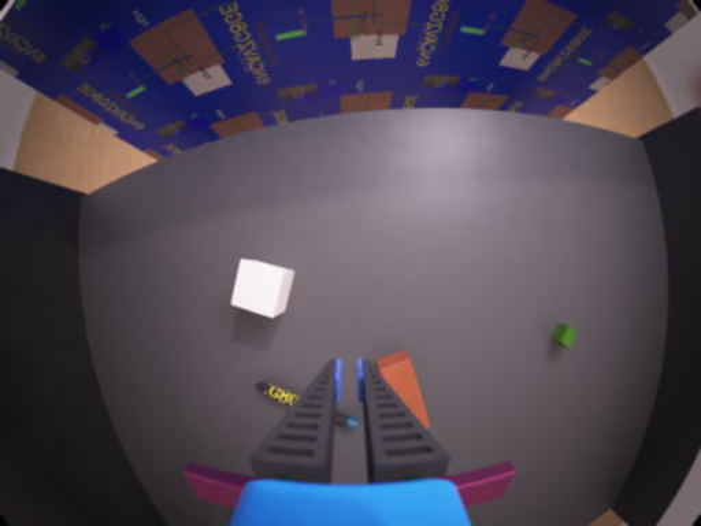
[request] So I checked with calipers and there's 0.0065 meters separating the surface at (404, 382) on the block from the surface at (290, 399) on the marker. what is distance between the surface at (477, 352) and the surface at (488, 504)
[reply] about 0.306 meters
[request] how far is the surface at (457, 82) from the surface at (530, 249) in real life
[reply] about 0.406 meters
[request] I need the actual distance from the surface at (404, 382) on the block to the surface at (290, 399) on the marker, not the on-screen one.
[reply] Roughly 0.128 meters. The 0.0065 meters figure must have the wrong number or unit.
